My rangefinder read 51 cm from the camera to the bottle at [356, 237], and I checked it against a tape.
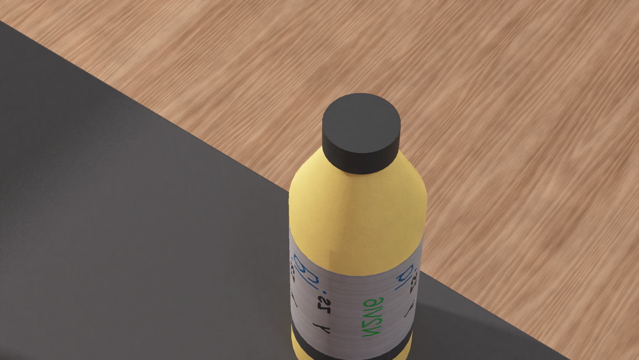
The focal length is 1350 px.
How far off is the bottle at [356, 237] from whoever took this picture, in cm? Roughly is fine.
51 cm.

